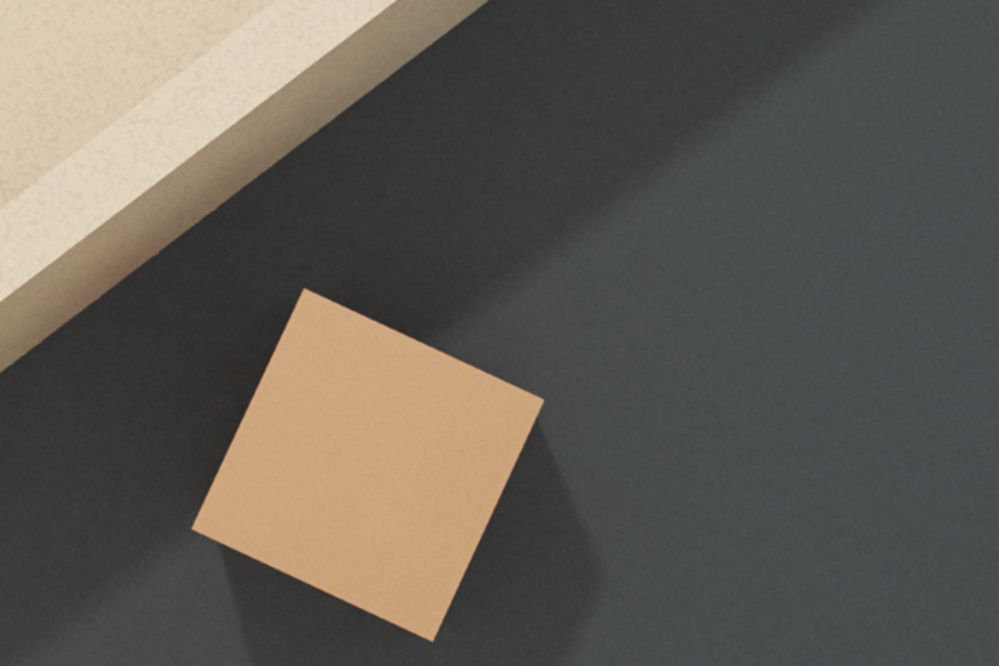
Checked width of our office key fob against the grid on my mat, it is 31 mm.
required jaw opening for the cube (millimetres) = 49
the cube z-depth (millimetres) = 468
